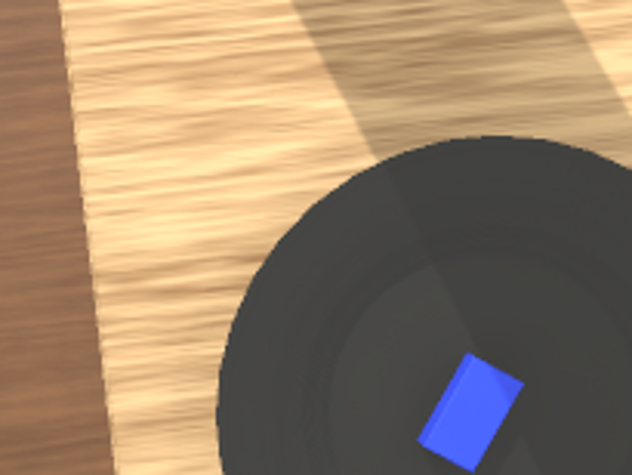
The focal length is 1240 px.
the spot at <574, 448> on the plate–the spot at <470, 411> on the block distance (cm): 4.6
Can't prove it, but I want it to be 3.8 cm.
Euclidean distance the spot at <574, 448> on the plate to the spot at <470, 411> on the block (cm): 4.6
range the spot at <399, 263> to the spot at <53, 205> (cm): 82.4
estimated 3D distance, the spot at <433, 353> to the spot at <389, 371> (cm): 1.7
